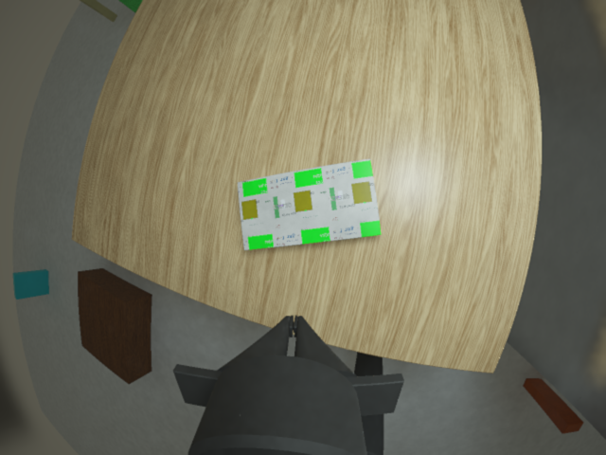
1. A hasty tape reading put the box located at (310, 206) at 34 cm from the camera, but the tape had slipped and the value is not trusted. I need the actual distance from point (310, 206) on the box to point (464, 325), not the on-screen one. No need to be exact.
roughly 30 cm
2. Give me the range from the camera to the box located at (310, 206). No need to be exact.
roughly 38 cm
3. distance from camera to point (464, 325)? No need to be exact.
roughly 34 cm
